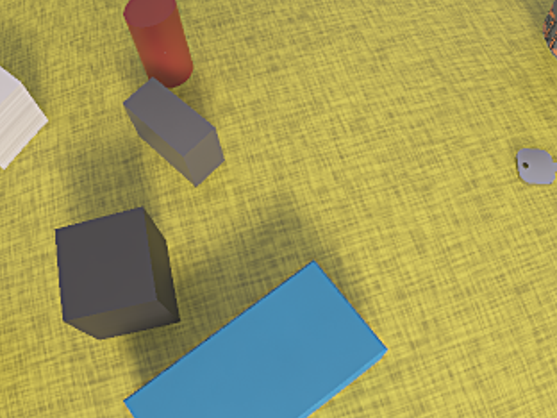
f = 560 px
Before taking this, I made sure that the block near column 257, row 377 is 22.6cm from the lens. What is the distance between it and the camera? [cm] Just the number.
22.6
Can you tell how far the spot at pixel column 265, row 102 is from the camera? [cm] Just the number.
31.9
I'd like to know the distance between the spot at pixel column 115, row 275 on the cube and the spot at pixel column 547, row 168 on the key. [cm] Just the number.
23.6
